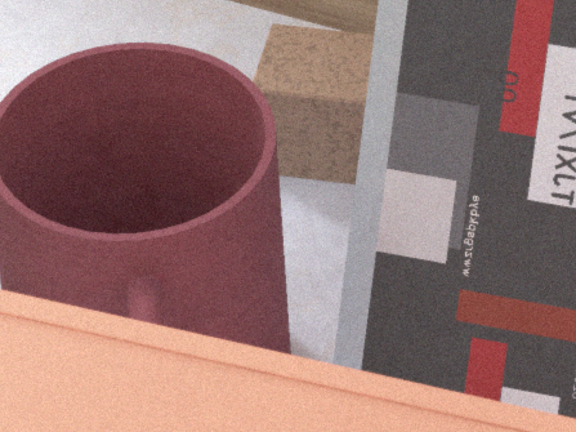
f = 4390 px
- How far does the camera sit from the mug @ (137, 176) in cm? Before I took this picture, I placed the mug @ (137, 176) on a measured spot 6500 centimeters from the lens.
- That 6500 centimeters doesn't fit this picture. I'd estimate 136 centimeters.
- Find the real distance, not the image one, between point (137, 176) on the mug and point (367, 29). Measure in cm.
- Roughly 19 centimeters
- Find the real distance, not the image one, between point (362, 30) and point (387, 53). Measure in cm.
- Roughly 23 centimeters
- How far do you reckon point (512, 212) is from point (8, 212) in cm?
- Roughly 15 centimeters
